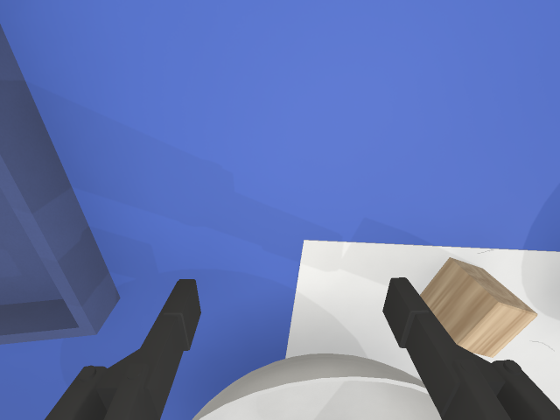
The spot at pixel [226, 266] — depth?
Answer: 5.7 in
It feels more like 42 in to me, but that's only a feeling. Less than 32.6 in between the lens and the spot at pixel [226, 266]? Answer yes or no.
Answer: yes
